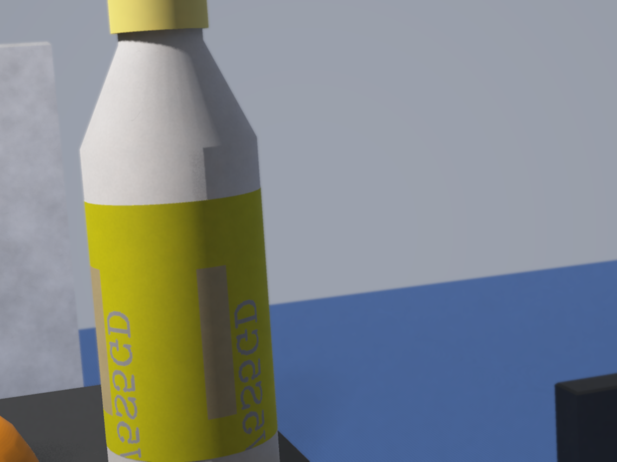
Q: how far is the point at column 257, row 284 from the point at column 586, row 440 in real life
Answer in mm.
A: 1633
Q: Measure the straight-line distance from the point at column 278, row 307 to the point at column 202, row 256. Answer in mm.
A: 4603
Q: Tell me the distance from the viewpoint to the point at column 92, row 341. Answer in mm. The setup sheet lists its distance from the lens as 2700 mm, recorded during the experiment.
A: 2700
